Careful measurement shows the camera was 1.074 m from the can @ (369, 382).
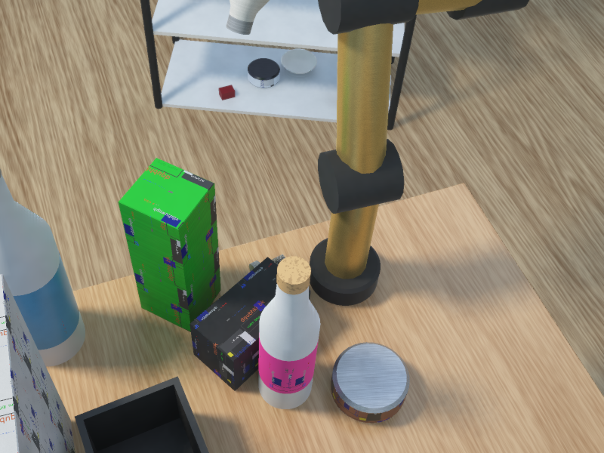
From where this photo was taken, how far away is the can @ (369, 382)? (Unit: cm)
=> You said it's 107.4cm.
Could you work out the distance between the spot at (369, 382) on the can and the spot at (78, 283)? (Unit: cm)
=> Straight line: 125.7cm.
